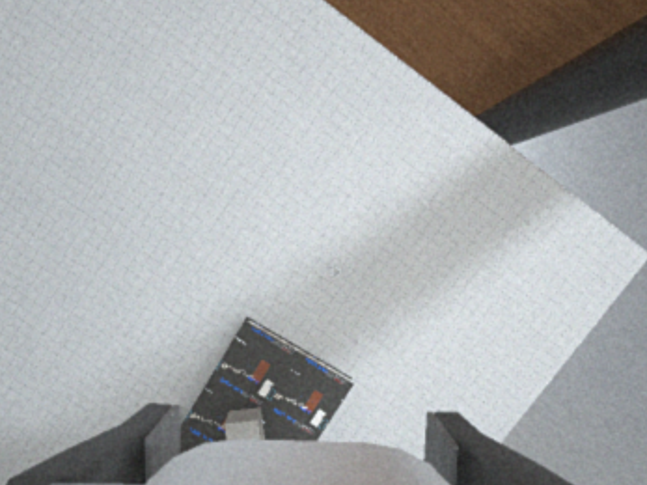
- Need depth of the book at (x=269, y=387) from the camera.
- 0.427m
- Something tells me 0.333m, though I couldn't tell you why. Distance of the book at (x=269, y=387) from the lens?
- 0.427m
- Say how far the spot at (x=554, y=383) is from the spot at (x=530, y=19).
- 1.089m
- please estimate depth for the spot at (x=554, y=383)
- 1.39m
